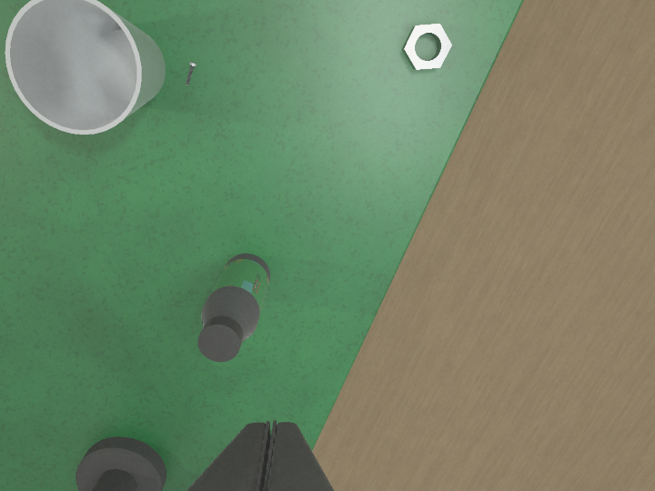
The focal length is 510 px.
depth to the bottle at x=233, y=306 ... 38.1 cm
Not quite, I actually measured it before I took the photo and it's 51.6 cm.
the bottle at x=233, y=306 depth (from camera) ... 51.6 cm
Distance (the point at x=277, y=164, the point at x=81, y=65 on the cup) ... 23.2 cm
